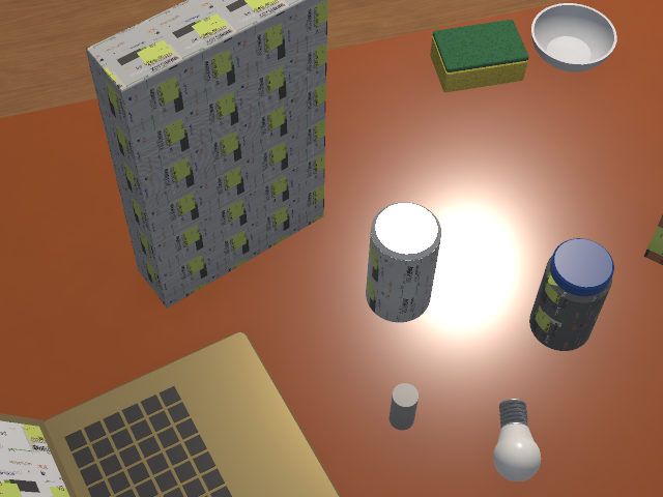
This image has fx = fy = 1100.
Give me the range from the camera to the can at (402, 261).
1.01 meters
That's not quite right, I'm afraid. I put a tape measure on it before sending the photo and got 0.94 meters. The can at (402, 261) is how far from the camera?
0.94 meters
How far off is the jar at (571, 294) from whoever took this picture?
0.94 meters
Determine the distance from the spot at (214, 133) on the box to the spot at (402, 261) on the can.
0.19 meters
